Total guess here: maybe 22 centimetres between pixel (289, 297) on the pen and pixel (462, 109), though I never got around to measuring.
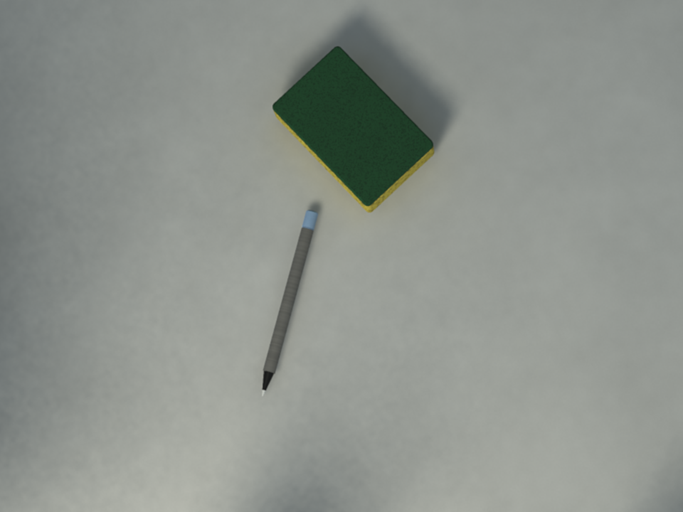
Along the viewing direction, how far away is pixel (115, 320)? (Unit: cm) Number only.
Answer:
176
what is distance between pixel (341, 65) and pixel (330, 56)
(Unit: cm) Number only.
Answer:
1
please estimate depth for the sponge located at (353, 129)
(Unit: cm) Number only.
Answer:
175
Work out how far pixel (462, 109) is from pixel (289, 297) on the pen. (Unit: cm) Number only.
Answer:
17
